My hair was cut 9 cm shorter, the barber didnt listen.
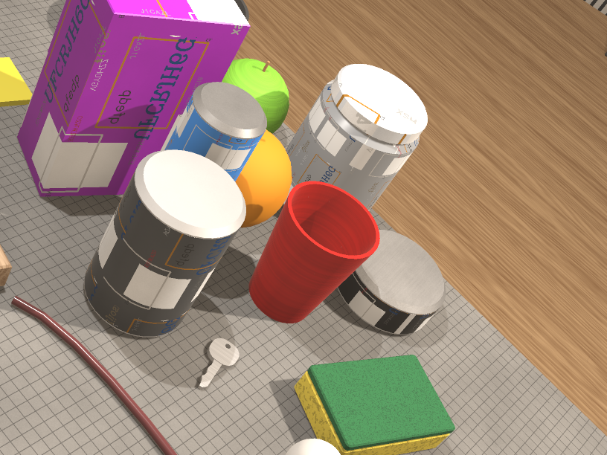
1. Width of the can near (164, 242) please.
approximately 7.1 cm
